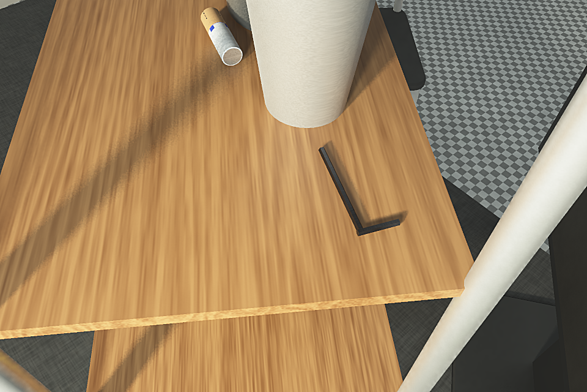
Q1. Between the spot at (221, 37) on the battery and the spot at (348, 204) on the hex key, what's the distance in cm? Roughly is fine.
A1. 15 cm.

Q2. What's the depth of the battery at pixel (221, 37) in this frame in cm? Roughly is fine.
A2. 33 cm.

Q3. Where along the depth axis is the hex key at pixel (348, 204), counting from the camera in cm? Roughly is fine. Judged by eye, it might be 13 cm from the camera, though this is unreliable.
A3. 26 cm.

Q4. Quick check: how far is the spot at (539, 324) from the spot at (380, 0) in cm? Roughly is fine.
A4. 234 cm.

